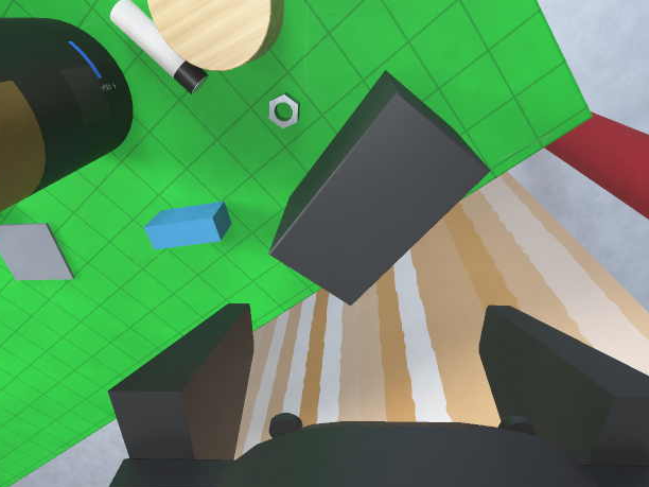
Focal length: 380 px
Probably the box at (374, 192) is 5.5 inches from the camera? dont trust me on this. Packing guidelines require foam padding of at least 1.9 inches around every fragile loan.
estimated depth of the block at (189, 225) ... 9.3 inches
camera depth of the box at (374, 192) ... 6.5 inches
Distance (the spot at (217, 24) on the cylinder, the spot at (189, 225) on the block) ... 4.5 inches
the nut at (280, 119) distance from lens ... 8.5 inches
